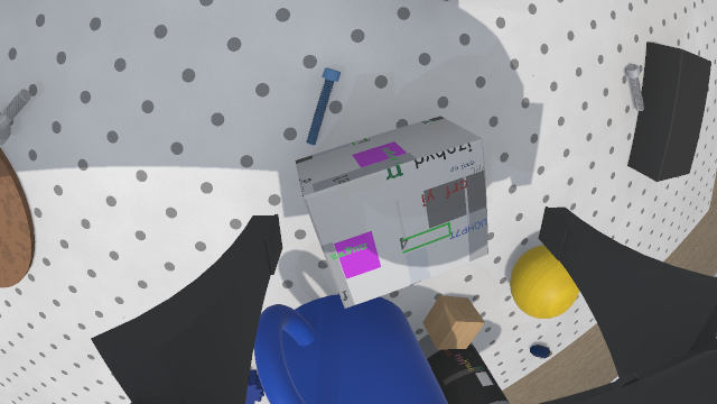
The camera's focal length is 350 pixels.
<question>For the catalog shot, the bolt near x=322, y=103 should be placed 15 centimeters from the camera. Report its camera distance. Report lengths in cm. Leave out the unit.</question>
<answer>12</answer>
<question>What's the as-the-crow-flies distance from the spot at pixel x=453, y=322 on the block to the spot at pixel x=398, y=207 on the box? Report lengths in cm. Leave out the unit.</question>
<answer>9</answer>
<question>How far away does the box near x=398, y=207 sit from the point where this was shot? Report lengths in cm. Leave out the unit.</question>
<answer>11</answer>
